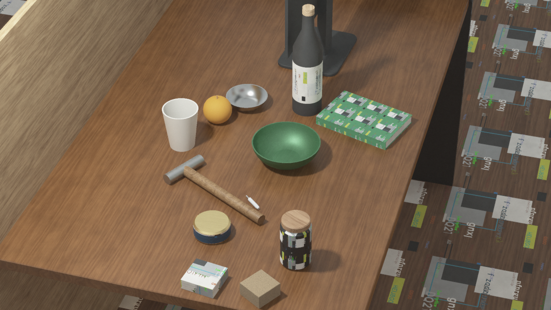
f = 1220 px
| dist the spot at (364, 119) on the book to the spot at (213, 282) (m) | 0.69 |
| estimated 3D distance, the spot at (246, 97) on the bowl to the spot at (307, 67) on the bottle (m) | 0.23 |
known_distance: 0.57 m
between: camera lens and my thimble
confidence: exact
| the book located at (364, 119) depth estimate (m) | 3.07 |
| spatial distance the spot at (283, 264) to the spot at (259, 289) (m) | 0.12 |
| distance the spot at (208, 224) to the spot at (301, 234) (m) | 0.25 |
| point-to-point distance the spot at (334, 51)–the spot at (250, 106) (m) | 0.34 |
